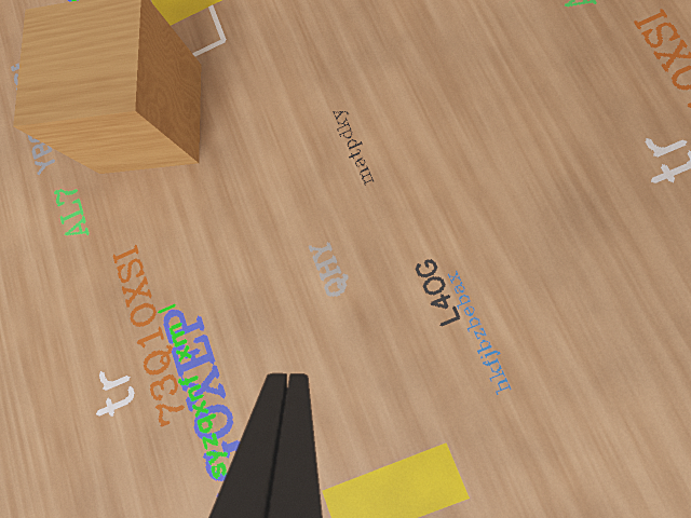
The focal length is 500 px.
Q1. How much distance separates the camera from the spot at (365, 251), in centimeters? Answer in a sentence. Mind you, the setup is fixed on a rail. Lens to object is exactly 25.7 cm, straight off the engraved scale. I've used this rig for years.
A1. The depth is 25.7 cm.

